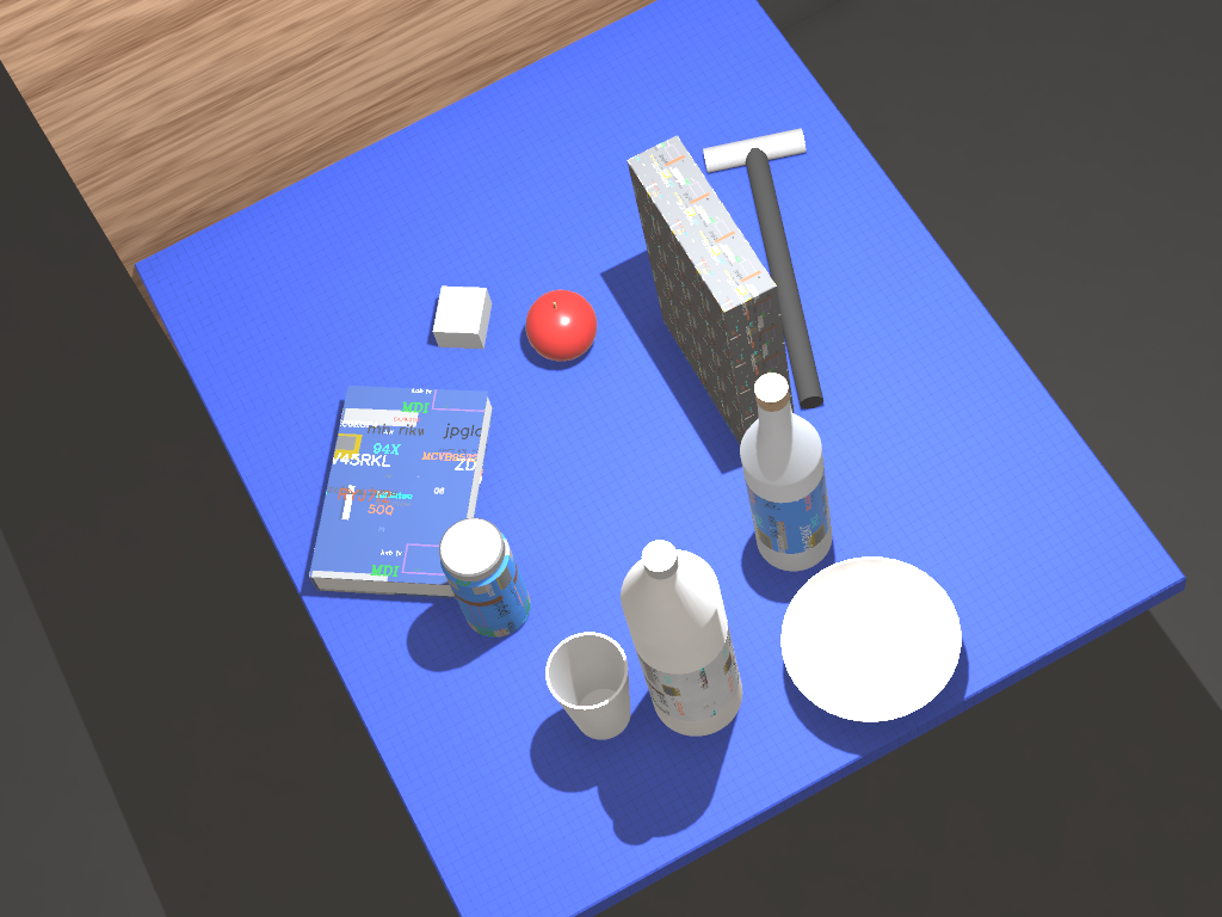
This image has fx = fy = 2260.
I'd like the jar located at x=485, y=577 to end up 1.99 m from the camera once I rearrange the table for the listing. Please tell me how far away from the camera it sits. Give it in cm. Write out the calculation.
Real size ≈ 6.5 cm
Opposite edges: (454, 591), (515, 562)
Size in the image = √((515 - 454)² + (591 - 562)²) = 68 px
Depth = focal length · real size / size in the image = 2260 · 6.5 / 68 = 216.0 cm
